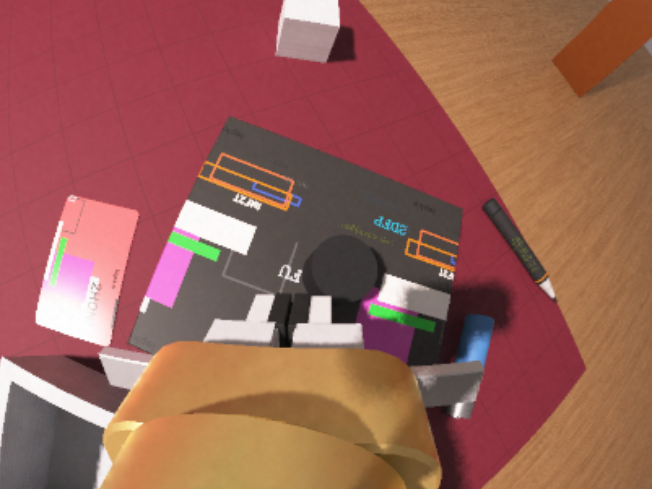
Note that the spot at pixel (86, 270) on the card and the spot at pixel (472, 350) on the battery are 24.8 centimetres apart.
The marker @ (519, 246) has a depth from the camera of 26.2 centimetres.
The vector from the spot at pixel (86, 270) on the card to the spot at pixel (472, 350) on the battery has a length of 24.8 centimetres.
